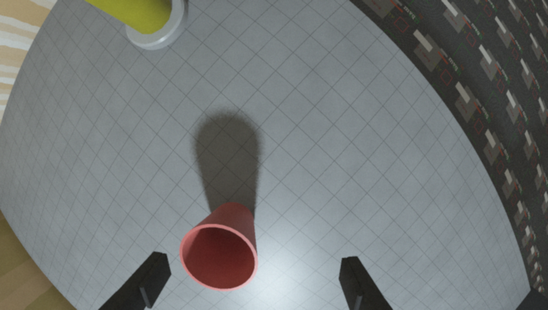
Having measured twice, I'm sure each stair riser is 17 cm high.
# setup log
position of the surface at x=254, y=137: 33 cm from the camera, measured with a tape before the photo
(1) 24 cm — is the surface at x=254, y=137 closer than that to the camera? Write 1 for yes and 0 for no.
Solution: 0
